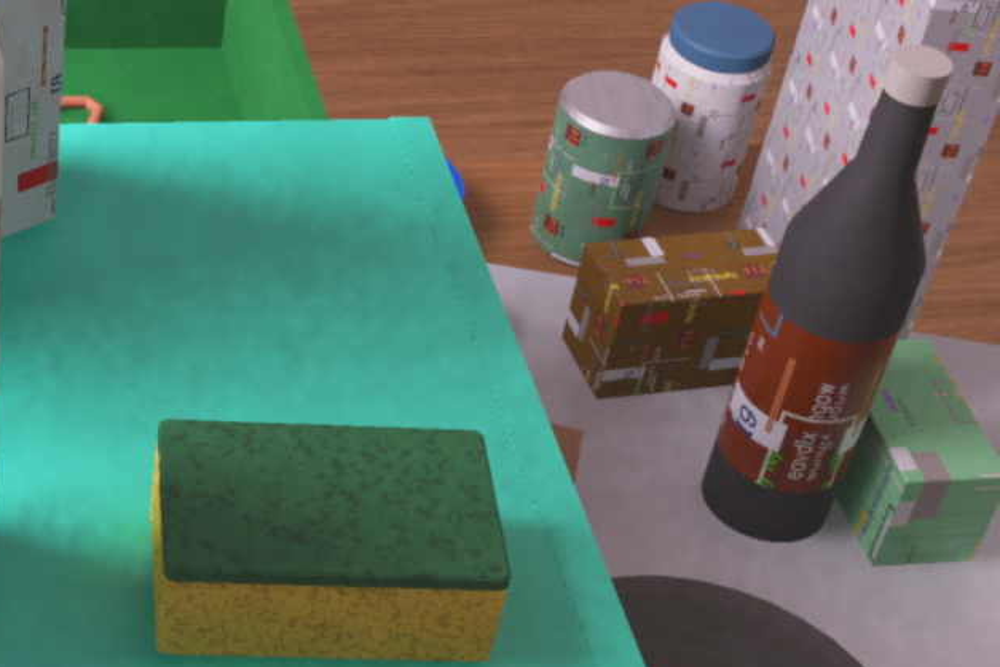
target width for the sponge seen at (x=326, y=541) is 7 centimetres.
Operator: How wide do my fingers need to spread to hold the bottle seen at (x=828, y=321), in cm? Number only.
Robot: 7.5
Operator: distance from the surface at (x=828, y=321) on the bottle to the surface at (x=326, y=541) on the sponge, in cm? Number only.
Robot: 61.6
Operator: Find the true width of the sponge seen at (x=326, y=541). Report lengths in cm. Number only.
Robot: 7.4
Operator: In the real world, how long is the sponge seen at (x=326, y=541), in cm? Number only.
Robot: 10.5
